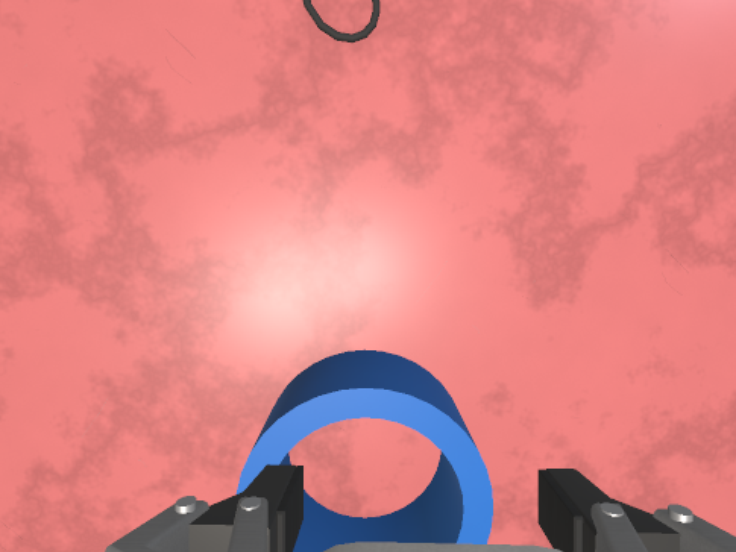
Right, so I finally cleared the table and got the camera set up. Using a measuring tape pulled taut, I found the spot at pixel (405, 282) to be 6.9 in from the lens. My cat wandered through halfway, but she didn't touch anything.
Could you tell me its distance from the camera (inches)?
Measured from the camera, the spot at pixel (405, 282) is 6.9 in away.
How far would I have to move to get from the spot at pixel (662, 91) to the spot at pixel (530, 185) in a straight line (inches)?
From the spot at pixel (662, 91) to the spot at pixel (530, 185) it is 2.5 in.
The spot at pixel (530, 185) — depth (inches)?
The spot at pixel (530, 185) is at a depth of 6.7 in.
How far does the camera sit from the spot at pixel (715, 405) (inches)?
The spot at pixel (715, 405) has a depth from the camera of 7.2 in.
